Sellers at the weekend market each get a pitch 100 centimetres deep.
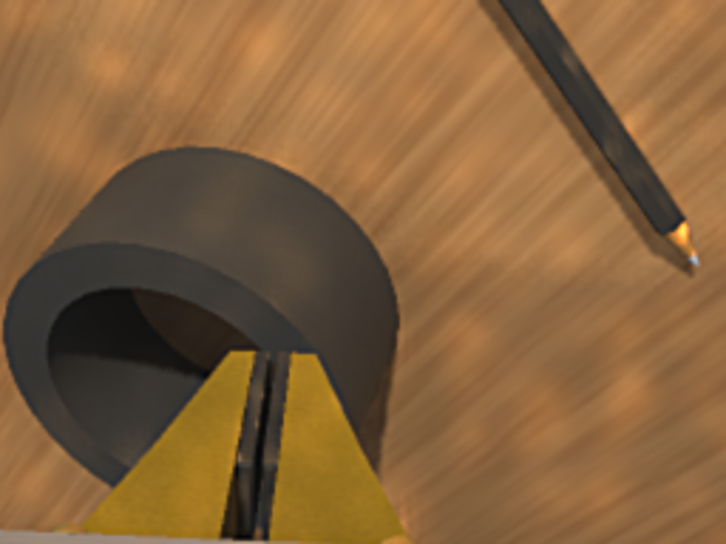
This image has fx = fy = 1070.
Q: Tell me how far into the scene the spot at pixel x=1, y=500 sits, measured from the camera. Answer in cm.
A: About 44 centimetres.
